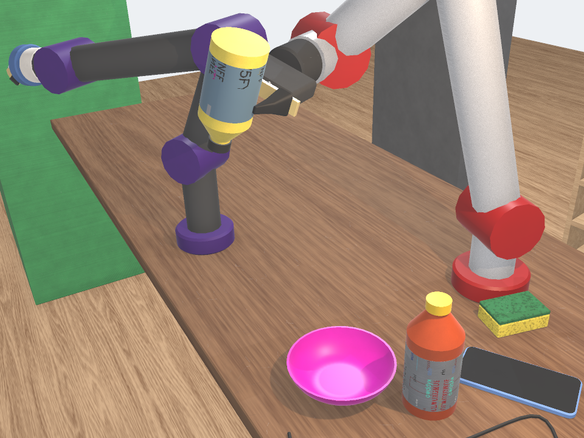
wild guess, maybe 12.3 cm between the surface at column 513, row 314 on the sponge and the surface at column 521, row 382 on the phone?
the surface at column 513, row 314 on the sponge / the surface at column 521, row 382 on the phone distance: 12.1 cm
